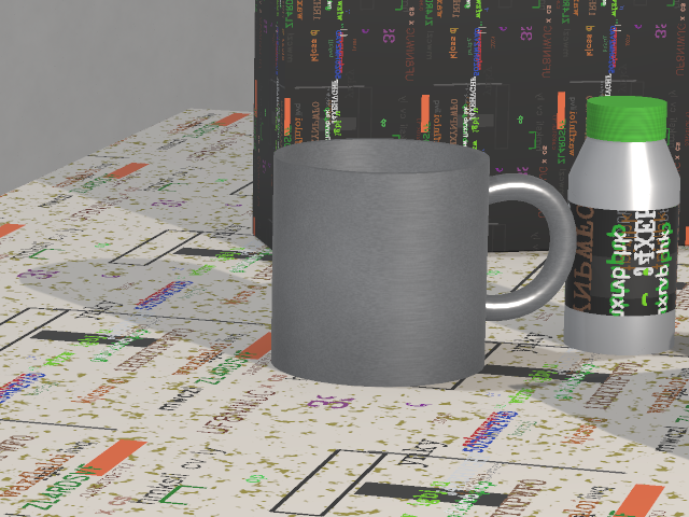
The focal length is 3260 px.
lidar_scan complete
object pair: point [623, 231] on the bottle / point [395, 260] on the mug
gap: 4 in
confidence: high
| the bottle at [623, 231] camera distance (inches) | 47 |
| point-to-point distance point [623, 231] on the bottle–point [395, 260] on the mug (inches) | 4 |
